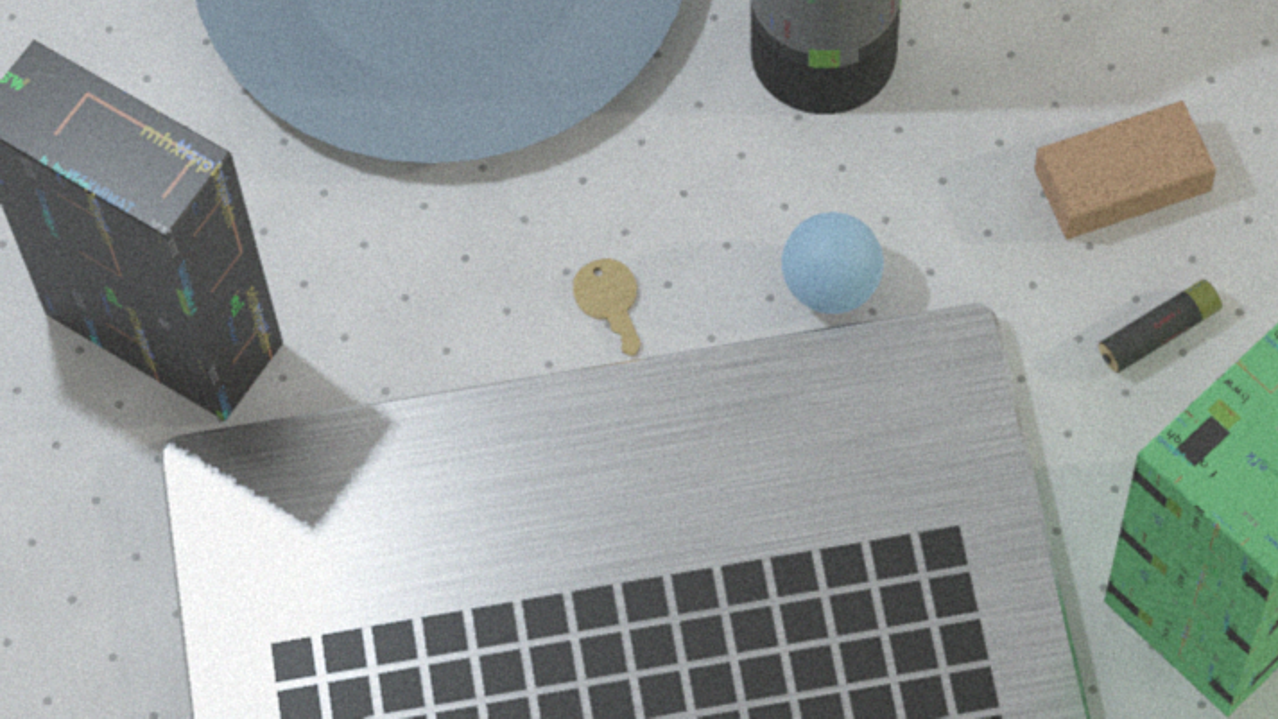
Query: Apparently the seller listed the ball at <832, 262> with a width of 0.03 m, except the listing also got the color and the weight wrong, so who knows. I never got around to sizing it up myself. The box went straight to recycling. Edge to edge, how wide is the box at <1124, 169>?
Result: 0.04 m wide.
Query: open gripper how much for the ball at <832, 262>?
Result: The ball at <832, 262>: about 0.04 m.
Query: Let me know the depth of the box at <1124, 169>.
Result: Looks like 1.49 m.
